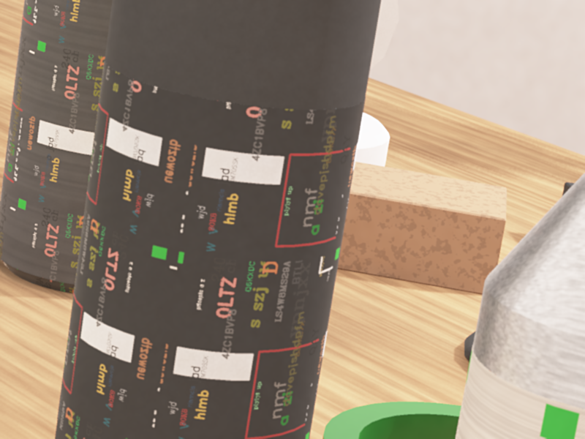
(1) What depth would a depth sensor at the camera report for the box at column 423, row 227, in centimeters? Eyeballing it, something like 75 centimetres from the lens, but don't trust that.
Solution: 96.6 centimetres
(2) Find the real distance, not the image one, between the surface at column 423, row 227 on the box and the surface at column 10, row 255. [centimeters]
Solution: 19.8 centimetres
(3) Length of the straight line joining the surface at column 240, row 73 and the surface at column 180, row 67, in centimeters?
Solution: 1.7 centimetres
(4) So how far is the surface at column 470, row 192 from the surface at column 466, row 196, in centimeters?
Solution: 0.9 centimetres
